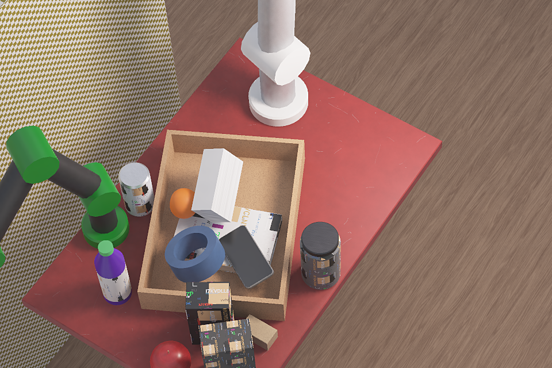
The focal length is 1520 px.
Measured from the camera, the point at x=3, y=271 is 3.56 m away.
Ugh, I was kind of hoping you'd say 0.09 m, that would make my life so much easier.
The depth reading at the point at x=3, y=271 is 3.56 m.
